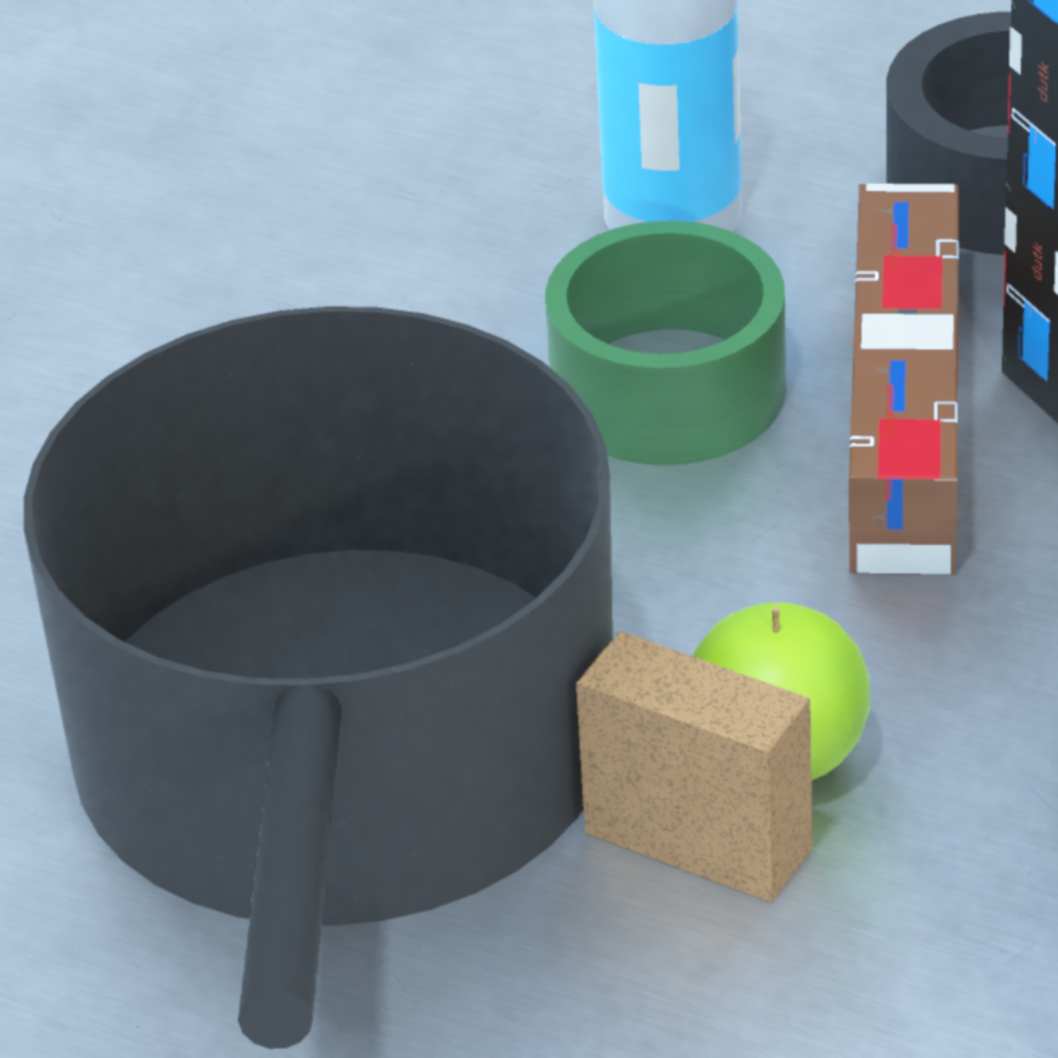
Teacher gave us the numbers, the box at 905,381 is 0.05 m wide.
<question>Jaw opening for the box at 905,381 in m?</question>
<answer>0.05 meters</answer>
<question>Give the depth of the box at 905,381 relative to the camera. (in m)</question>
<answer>approx. 2.11 meters</answer>
